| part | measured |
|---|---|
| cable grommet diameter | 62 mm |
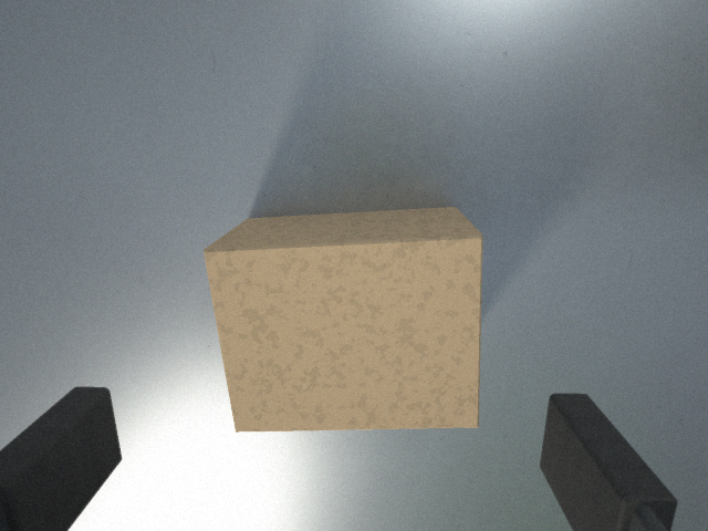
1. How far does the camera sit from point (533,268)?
Its depth is about 215 mm.
